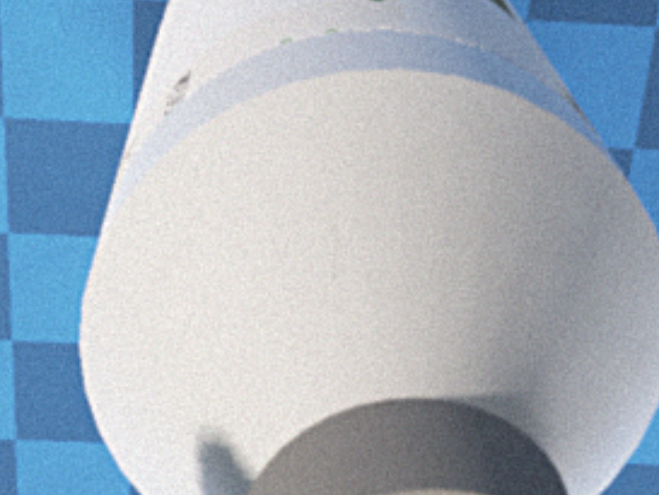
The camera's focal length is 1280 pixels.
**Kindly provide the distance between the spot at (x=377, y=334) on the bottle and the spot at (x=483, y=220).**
My estimate is 0.017 m.

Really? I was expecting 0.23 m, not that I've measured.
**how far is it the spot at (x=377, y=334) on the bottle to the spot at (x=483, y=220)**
~0.017 m

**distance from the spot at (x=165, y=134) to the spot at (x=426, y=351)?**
~0.043 m

